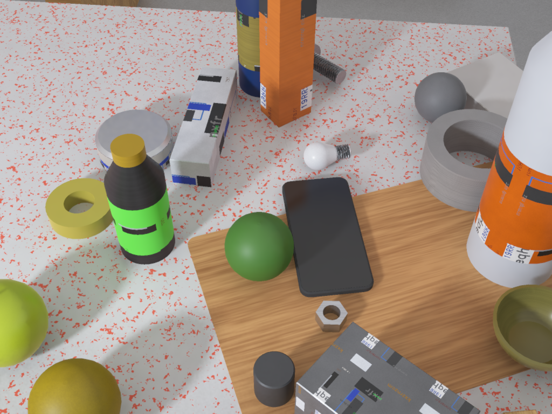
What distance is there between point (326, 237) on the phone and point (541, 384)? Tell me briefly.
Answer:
I get 0.241 m.
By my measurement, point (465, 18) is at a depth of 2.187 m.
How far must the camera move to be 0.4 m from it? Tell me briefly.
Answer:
It works out to 1.787 m.
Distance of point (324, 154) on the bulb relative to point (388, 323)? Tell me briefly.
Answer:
0.208 m
